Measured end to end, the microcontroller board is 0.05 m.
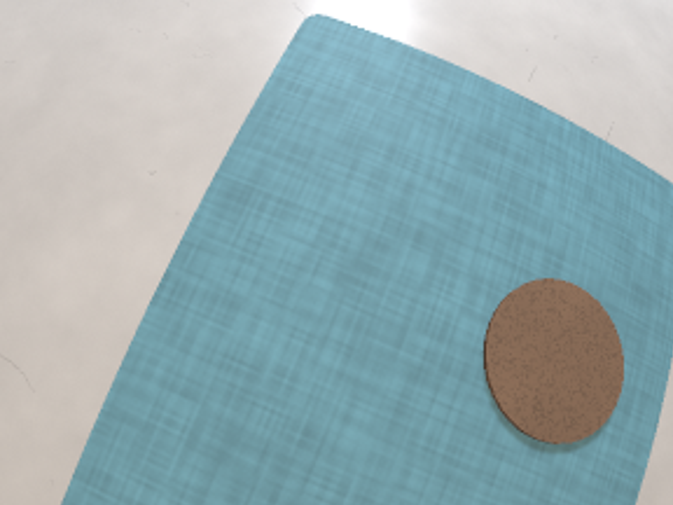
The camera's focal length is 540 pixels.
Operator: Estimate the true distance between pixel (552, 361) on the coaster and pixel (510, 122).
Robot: They're about 0.156 m apart.
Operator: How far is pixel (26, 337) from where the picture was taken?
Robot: The depth is 0.254 m.
